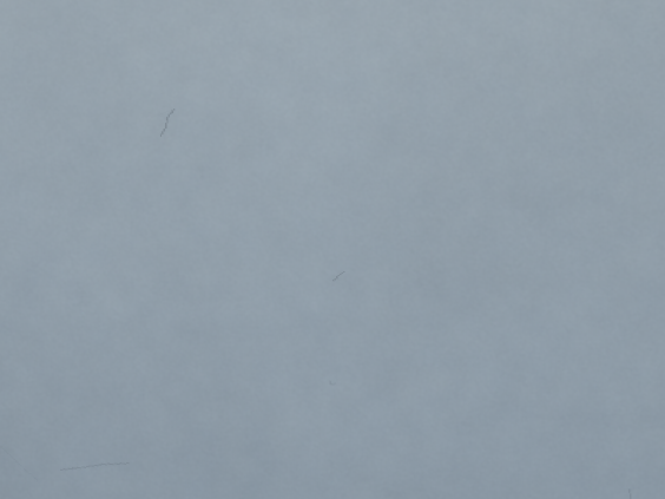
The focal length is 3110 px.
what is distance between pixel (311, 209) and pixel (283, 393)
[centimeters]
Approx. 3.7 cm
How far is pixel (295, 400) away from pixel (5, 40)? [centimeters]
Approx. 7.7 cm
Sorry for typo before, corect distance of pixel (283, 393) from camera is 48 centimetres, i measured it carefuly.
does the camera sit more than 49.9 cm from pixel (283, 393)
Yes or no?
No
